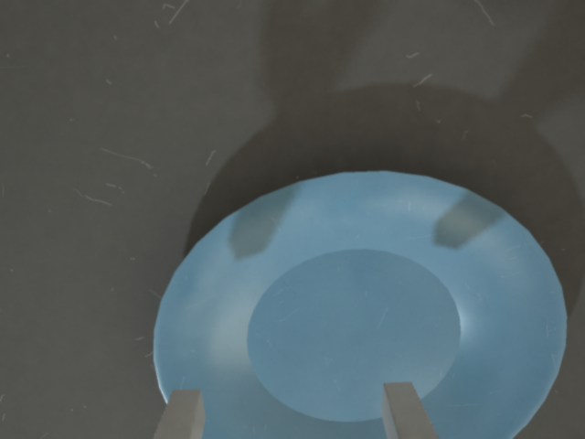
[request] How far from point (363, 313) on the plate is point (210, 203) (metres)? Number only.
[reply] 0.079
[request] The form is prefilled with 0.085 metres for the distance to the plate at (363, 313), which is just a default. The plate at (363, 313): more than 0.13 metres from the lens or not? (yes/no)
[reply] Yes.
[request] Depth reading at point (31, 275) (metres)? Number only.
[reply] 0.176
